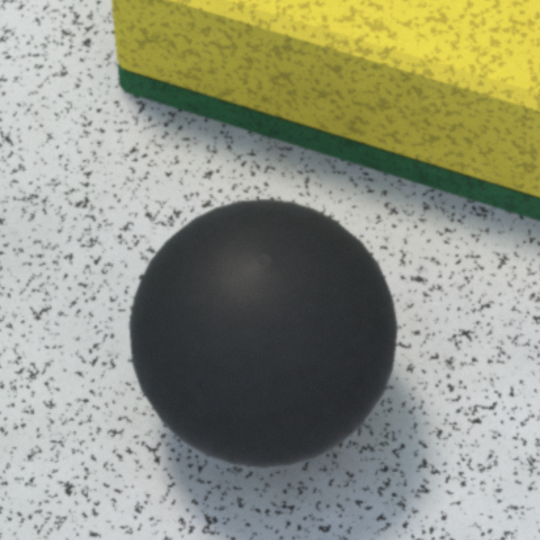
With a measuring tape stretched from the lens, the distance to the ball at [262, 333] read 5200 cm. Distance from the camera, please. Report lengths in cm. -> Roughly 28.8 cm. The 5200 cm figure must have the wrong number or unit.
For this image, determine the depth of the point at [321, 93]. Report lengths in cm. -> about 34 cm
